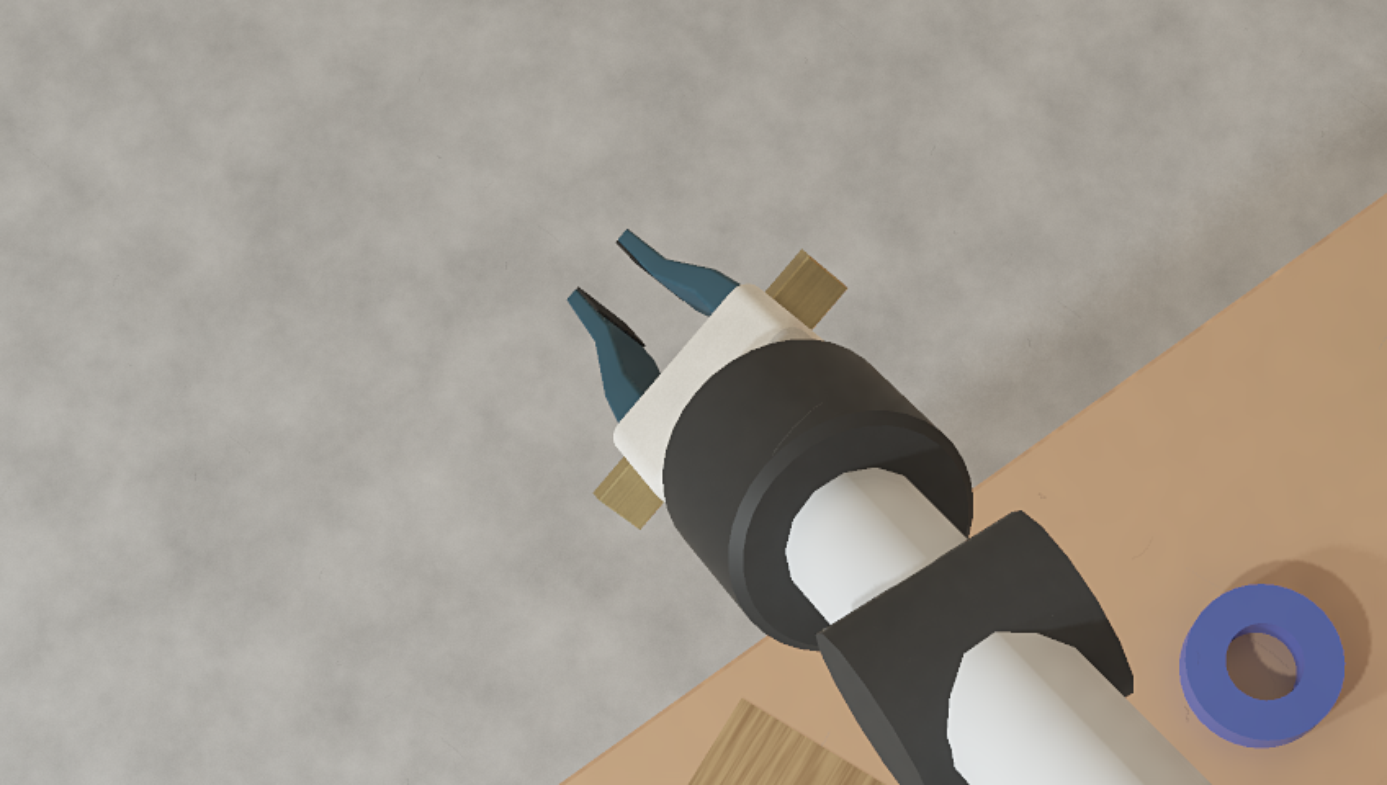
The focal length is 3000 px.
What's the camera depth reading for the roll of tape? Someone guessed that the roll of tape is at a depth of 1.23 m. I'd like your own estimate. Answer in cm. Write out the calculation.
True size: about 6.4 cm
Edges: (1195, 621), (1328, 710)
Apparent size = sqrt((1328 - 1195)^2 + (710 - 621)^2) = 160 px
Depth = focal length * true size / apparent size = 3000 * 6.4 / 160 = 120.0 cm
